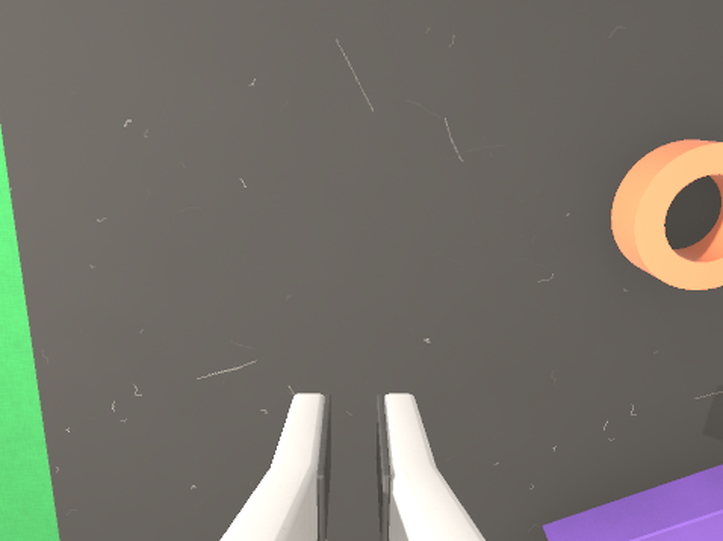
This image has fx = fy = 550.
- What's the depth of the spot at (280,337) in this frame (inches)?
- Approximately 9 inches
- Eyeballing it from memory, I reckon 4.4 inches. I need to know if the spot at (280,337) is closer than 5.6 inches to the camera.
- No
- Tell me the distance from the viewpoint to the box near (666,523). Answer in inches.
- Approximately 9 inches
